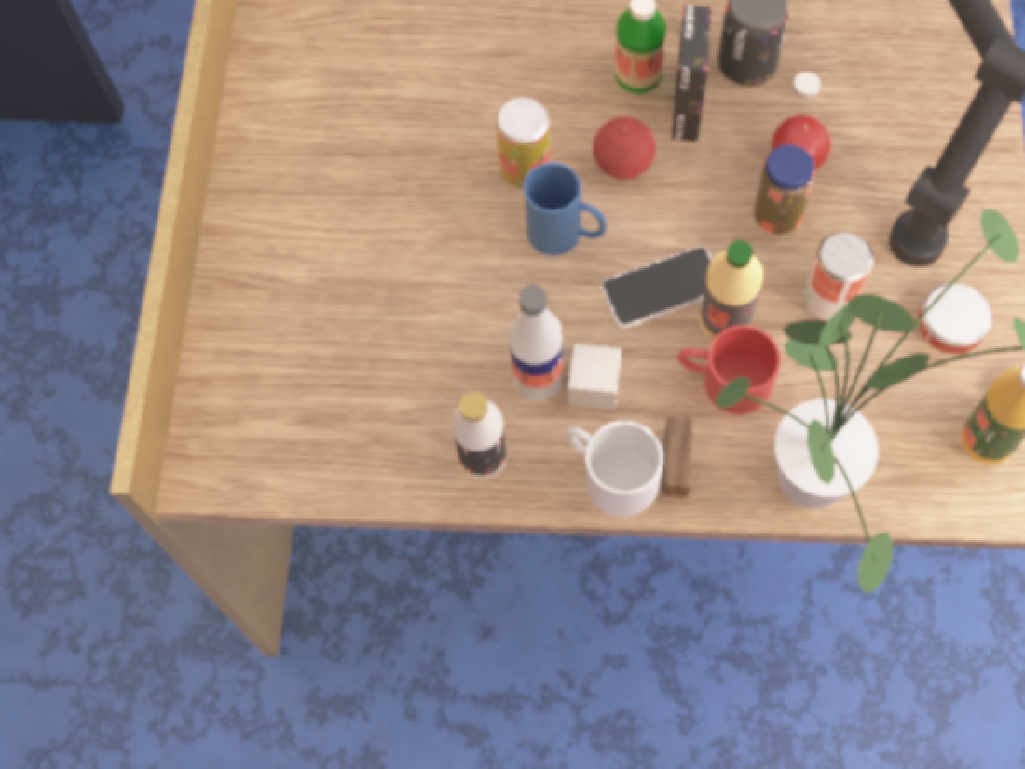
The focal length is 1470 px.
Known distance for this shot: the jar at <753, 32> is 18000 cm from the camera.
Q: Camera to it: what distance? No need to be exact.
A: 18000 cm can't be right. It looks like about 186 cm.
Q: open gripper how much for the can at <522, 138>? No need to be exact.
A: The can at <522, 138>: about 6 cm.
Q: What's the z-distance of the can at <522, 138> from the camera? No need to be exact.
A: Approximately 180 cm.
